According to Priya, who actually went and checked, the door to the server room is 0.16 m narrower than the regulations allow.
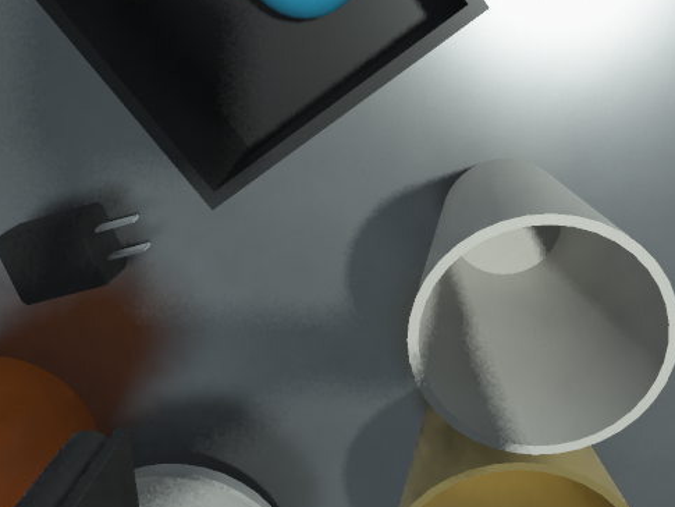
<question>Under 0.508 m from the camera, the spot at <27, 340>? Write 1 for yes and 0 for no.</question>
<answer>1</answer>
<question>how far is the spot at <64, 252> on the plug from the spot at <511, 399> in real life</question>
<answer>Estimated: 0.183 m.</answer>
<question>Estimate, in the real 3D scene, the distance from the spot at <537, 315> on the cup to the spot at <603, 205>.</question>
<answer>The distance is about 0.058 m.</answer>
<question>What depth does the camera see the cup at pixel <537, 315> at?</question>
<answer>Roughly 0.258 m.</answer>
